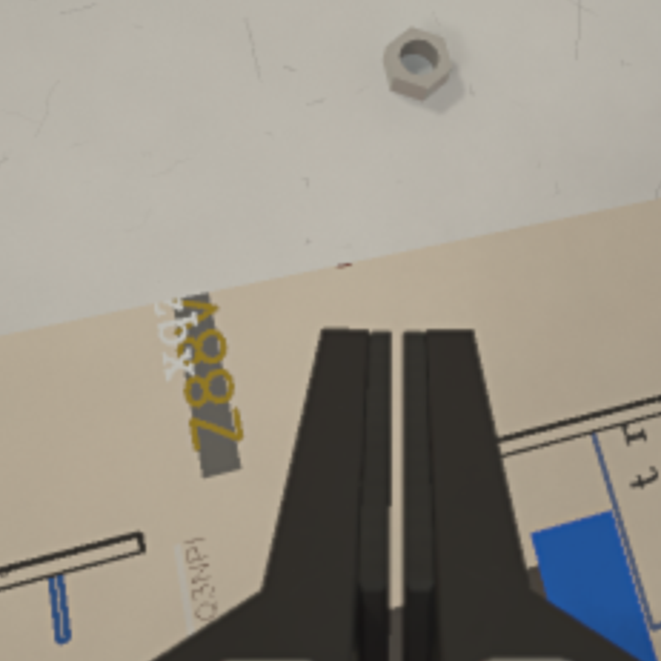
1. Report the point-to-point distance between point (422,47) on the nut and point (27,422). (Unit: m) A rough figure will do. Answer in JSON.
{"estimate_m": 0.11}
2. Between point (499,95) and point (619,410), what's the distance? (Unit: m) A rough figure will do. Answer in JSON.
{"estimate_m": 0.07}
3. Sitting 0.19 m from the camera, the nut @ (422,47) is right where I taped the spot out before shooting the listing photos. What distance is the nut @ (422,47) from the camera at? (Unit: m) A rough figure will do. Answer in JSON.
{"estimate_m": 0.19}
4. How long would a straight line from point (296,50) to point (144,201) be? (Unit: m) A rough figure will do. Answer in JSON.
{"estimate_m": 0.05}
